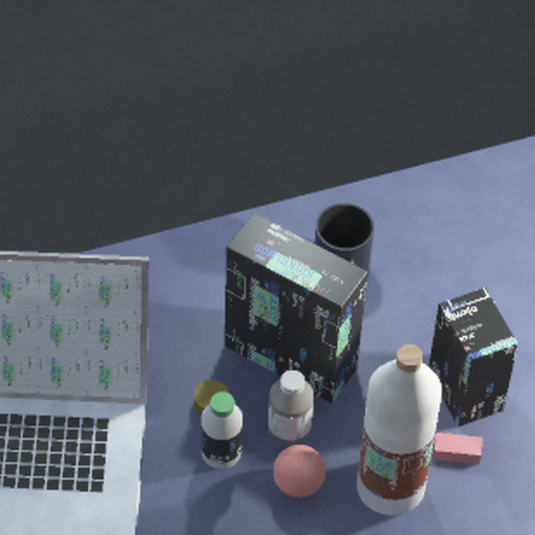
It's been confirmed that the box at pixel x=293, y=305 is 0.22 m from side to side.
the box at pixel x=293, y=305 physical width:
0.22 m
